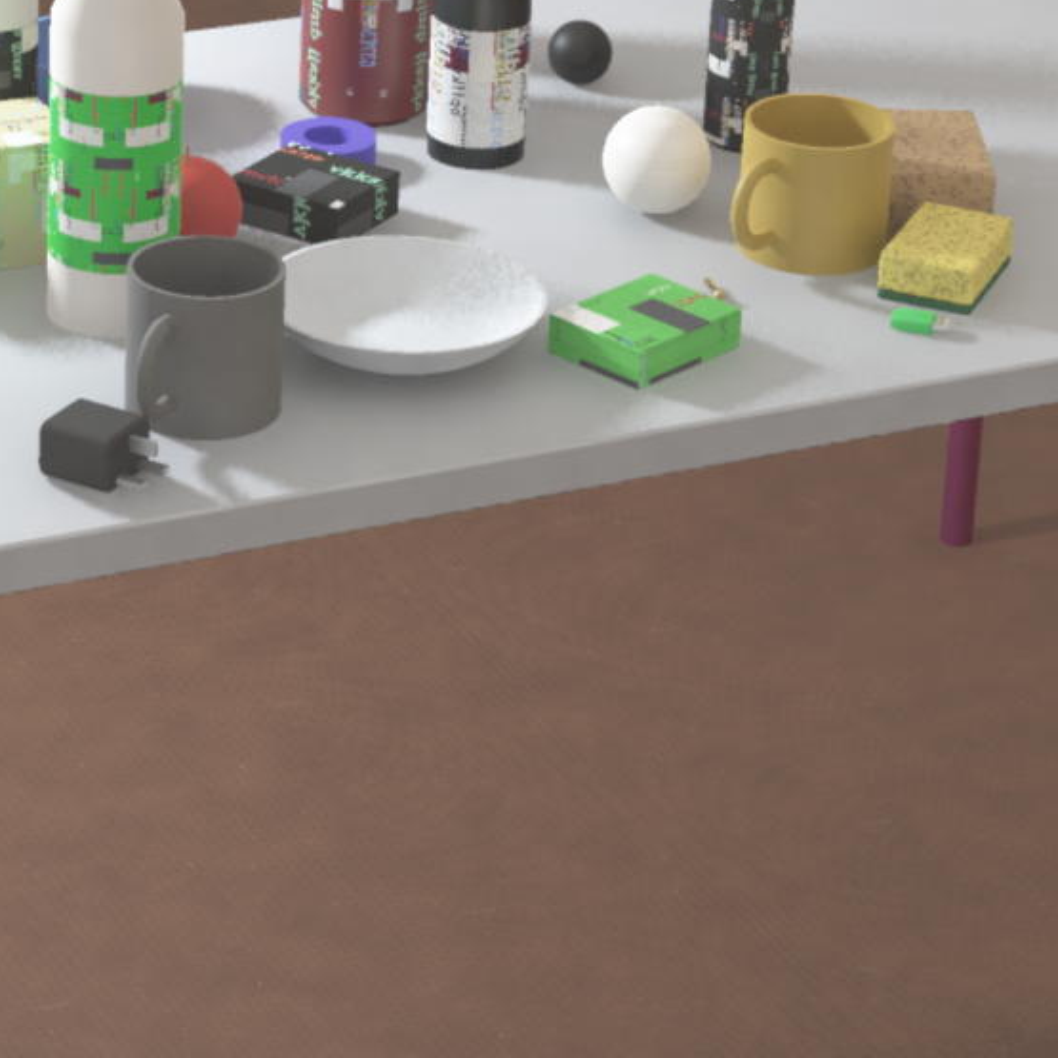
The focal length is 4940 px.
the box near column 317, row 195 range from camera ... 299 cm
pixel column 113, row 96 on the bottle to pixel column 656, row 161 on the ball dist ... 39 cm
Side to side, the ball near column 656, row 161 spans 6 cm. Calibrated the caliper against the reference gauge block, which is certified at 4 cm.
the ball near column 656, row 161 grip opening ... 6 cm
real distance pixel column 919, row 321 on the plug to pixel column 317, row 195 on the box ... 35 cm
